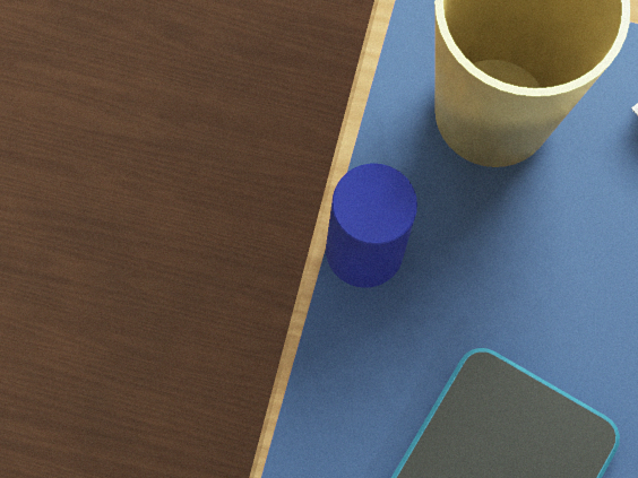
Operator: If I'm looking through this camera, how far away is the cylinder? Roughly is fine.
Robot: 70 centimeters
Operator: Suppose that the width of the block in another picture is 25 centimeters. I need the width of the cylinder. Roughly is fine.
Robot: 3 centimeters
